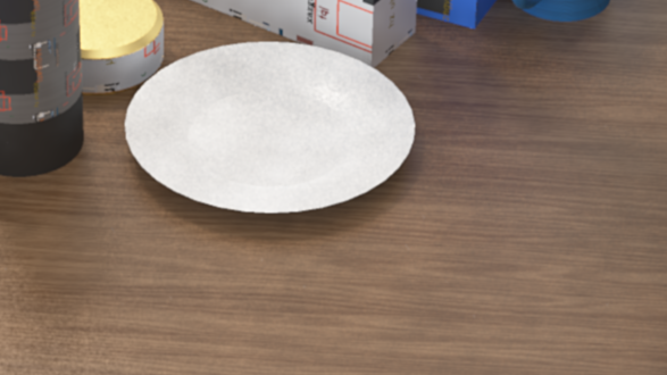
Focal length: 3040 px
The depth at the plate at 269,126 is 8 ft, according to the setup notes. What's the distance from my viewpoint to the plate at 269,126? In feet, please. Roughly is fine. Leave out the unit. 8
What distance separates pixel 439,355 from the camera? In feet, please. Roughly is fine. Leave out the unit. 7
